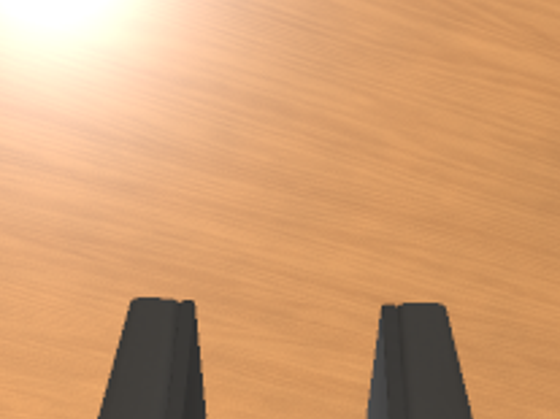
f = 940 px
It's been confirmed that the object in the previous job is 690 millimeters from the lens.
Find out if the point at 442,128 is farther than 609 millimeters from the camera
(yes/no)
No
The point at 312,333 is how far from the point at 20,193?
Approx. 165 millimeters
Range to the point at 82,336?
Approx. 493 millimeters
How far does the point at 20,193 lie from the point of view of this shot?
Approx. 419 millimeters
